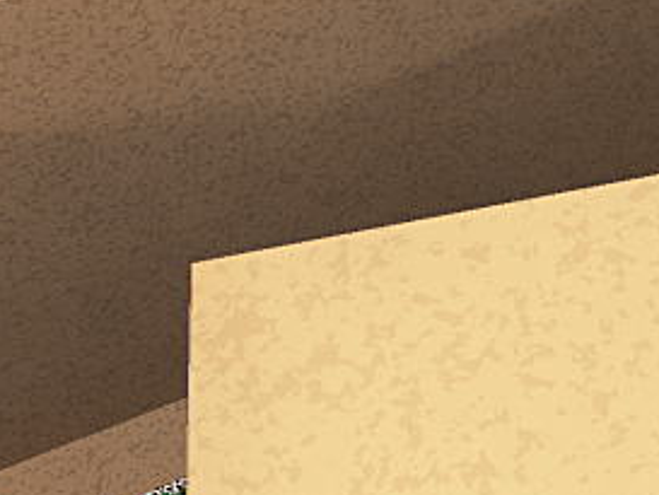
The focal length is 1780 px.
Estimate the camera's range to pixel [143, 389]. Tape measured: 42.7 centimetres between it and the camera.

The depth is 42.7 centimetres.

